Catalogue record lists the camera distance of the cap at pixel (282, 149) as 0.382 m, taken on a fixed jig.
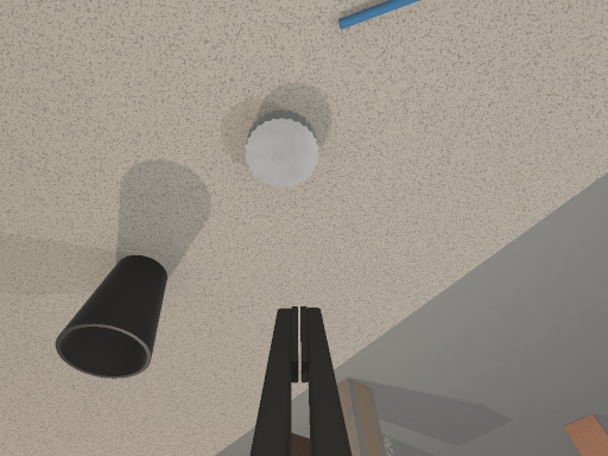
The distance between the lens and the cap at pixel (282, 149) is 0.382 m.
